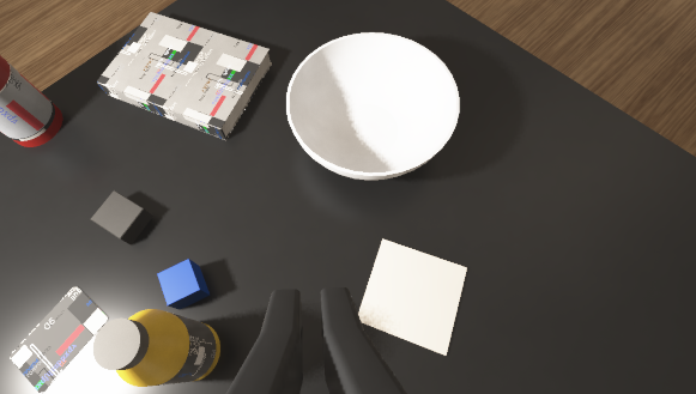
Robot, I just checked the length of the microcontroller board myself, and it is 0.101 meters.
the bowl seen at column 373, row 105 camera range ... 0.477 meters.
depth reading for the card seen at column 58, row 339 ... 0.374 meters.
